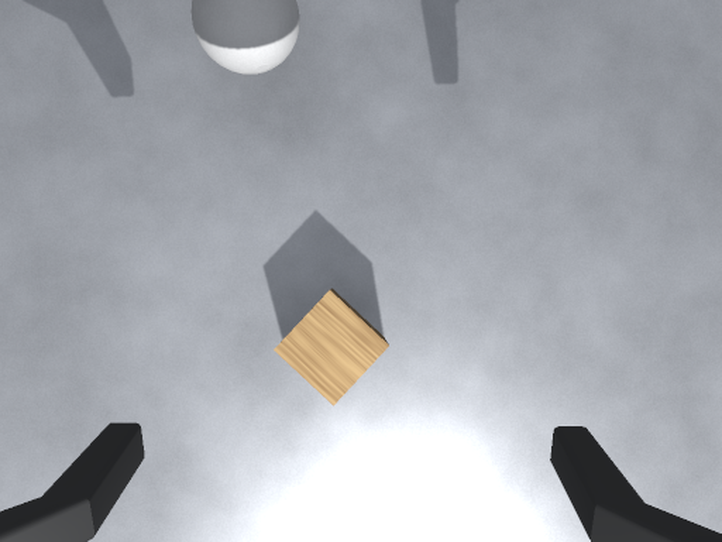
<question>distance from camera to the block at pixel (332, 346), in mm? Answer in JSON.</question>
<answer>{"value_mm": 215}</answer>
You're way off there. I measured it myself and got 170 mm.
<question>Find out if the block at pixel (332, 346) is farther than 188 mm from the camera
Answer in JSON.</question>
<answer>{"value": false}</answer>
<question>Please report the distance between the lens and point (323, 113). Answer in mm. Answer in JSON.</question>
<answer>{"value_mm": 195}</answer>
